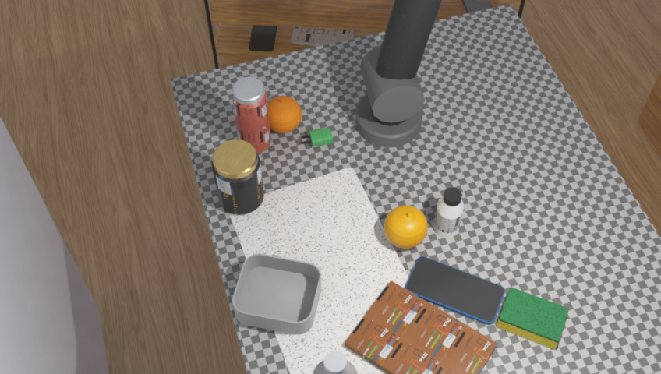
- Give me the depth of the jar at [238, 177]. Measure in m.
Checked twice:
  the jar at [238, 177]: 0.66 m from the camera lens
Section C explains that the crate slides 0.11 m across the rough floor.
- It's 0.66 m.
